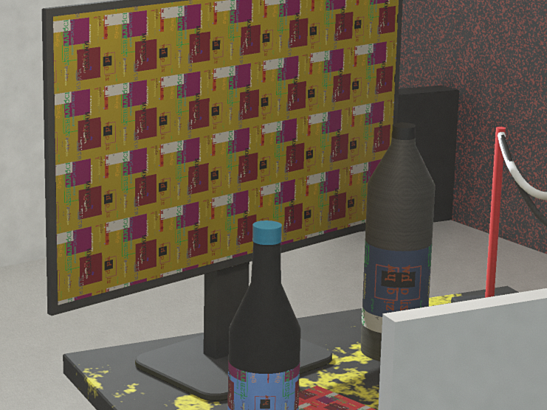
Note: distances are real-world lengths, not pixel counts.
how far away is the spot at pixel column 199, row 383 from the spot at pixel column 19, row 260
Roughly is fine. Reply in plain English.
It's about 2.8 metres.
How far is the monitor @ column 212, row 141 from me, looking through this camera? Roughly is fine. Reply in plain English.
It's about 2 metres away.
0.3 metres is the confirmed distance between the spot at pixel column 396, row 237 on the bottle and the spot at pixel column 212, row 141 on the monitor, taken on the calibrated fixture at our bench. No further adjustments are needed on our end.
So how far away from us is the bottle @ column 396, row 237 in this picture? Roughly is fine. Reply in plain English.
2.2 metres.
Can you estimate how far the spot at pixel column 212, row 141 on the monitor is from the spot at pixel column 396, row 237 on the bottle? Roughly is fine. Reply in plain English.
It's 0.3 metres, as stated.
